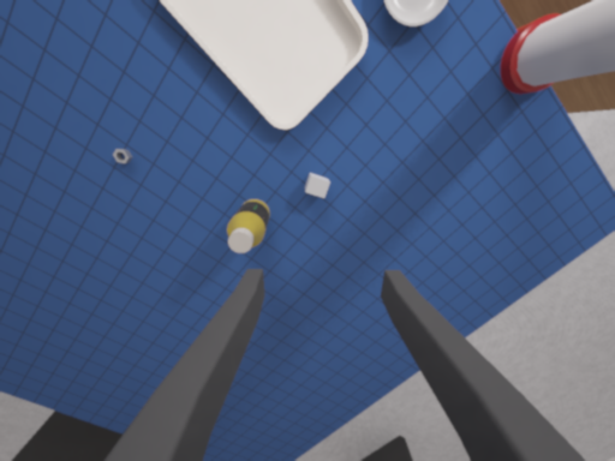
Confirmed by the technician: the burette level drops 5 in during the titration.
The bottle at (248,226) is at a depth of 12 in.
